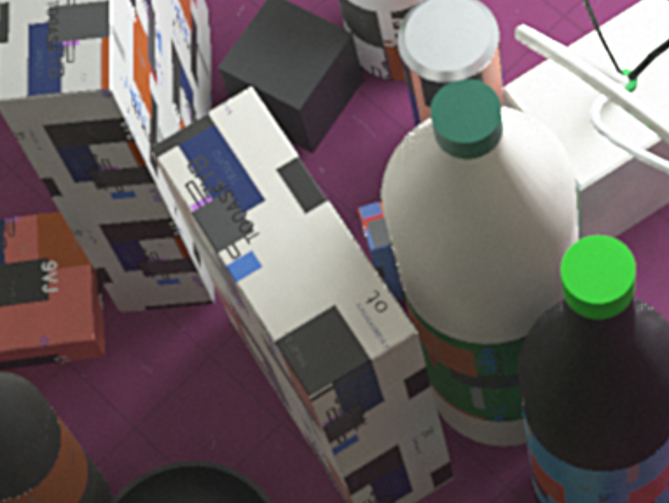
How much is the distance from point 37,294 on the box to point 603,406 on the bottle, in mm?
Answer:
Straight line: 391 mm.
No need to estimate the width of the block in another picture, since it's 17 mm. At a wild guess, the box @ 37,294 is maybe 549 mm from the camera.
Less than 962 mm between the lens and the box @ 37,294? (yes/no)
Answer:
No
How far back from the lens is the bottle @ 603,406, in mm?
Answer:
Its depth is about 908 mm.
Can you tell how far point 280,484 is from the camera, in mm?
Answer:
Estimated at 1135 mm.
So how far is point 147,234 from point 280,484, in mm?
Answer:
It comes to 159 mm.
